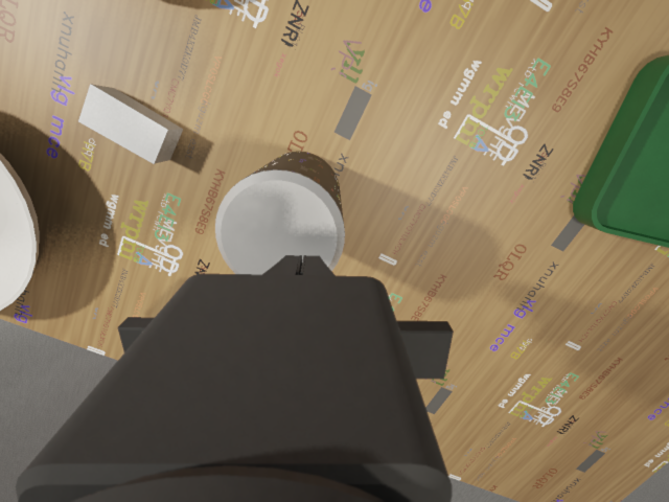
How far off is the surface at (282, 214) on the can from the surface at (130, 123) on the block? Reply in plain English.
Roughly 15.8 centimetres in a straight line.
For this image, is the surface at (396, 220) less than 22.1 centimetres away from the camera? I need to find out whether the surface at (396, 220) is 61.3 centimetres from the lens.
No.
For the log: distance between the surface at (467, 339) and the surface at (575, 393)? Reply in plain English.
Around 14.7 centimetres.
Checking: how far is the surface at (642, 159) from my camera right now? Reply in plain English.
The depth is 26.8 centimetres.
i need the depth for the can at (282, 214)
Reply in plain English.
I'd estimate 16.1 centimetres.
